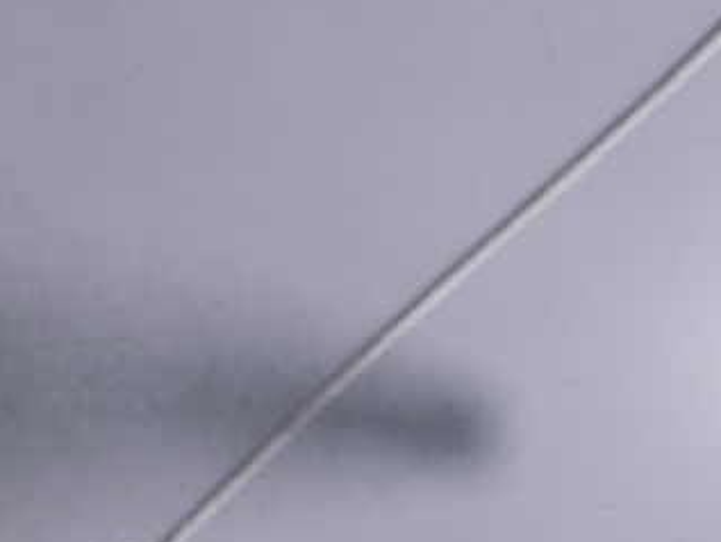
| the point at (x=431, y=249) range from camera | 178 mm. |
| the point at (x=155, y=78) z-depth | 182 mm. |
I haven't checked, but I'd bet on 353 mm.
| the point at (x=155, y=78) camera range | 182 mm. |
